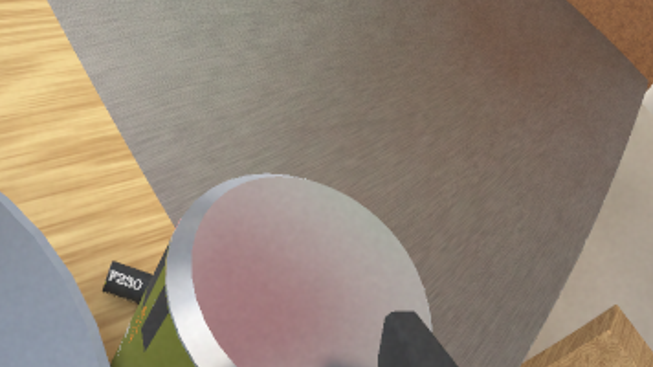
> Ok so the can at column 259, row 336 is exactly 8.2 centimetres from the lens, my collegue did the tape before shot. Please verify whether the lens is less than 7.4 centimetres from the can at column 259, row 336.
No
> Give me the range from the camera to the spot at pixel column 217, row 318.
8 centimetres
